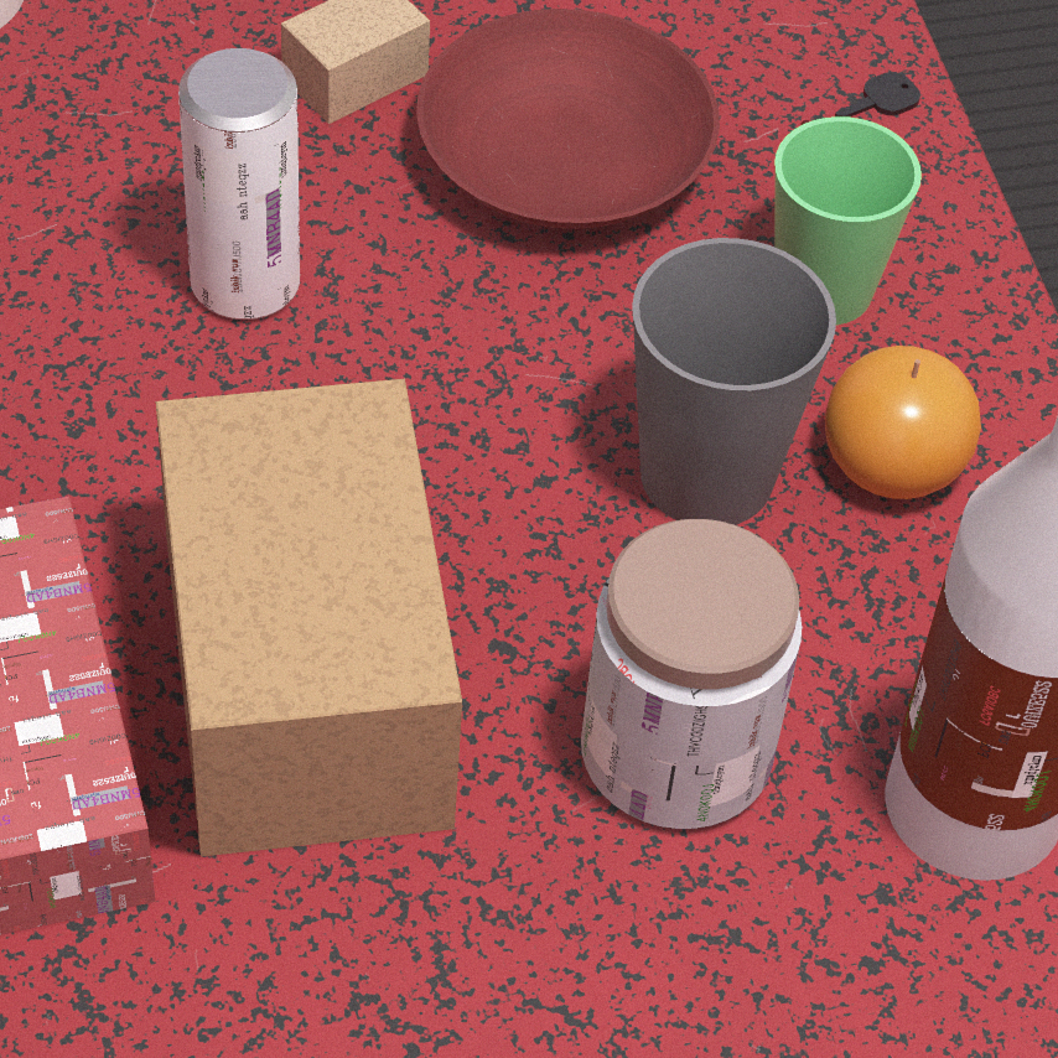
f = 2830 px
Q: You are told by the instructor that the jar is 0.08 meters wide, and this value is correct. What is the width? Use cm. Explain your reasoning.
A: Physical span: about 8.0 cm (given)
Answer: 8.0 cm
